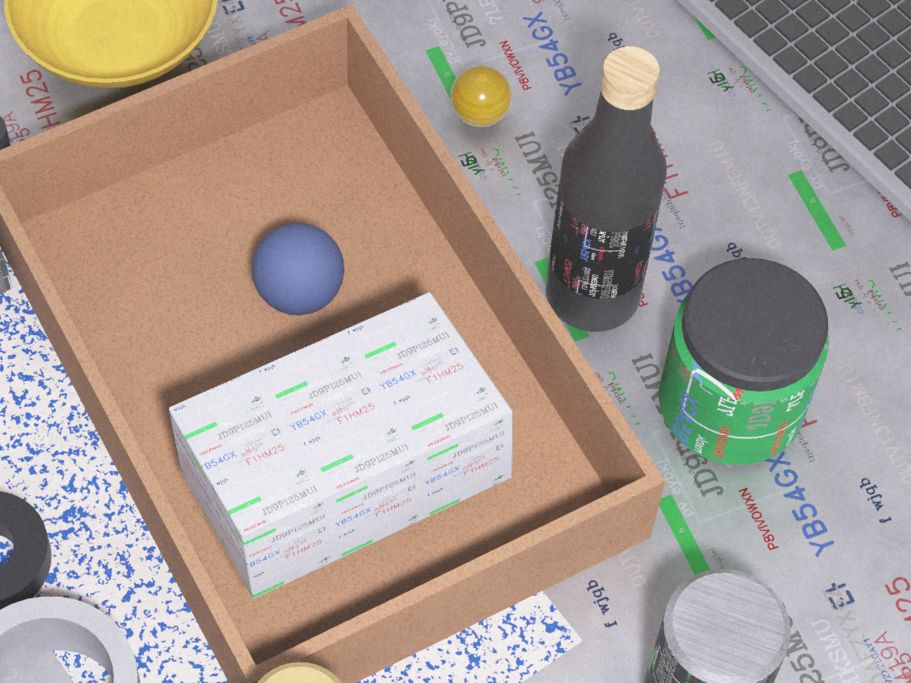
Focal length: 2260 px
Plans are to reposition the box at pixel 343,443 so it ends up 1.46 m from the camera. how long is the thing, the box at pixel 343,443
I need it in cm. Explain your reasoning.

Distance ≈ 125.3 cm
Endpoints: (202, 507), (486, 373)
Span in the image = √((486 − 202)² + (507 − 373)²) = 314 px
Physical span = distance × span in the image ÷ focal length = 125.3 × 314 ÷ 2260 = 17.4 cm
